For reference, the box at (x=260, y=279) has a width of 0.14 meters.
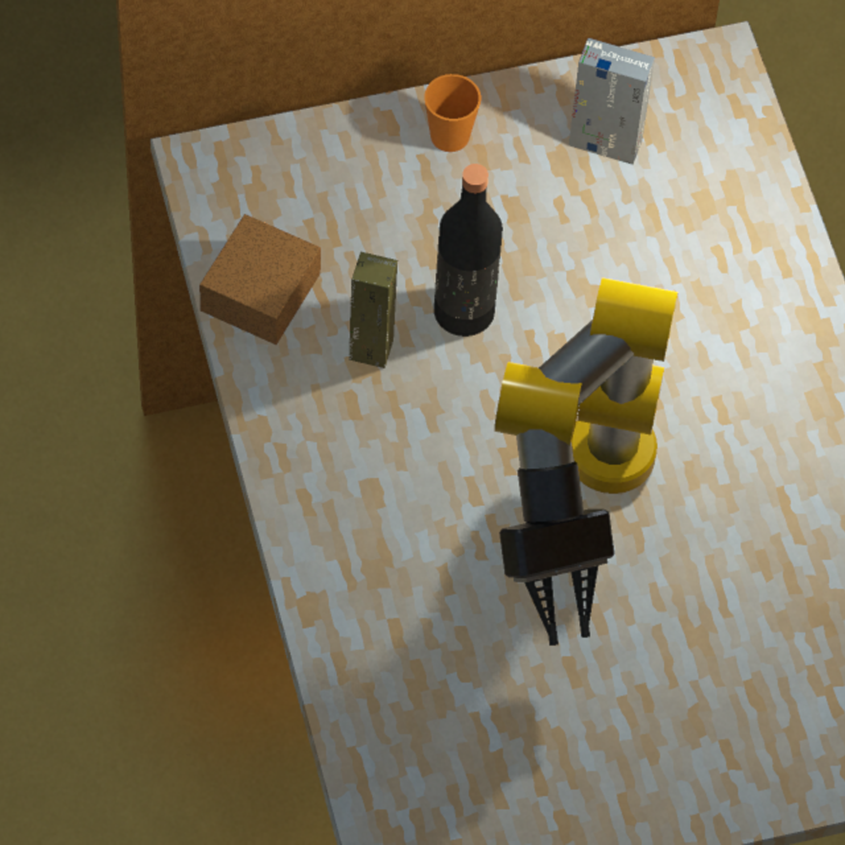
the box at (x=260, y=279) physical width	0.14 meters
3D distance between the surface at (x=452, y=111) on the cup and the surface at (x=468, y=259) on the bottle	0.43 meters
